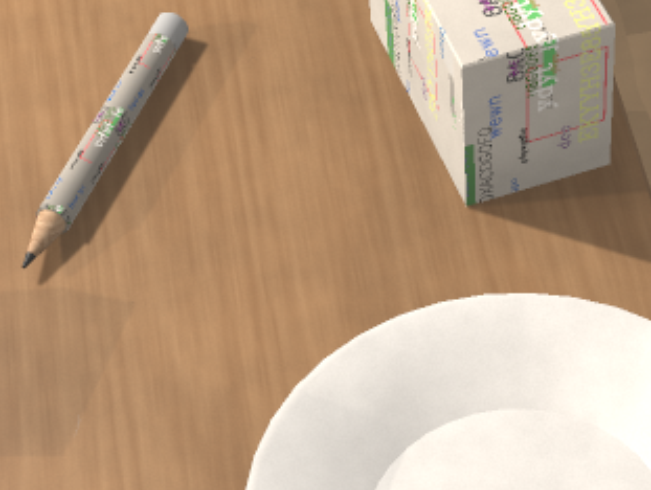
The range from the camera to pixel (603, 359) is 805 mm.
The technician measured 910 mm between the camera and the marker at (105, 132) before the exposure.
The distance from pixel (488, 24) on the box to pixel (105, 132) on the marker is 169 mm.
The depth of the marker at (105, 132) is 910 mm.
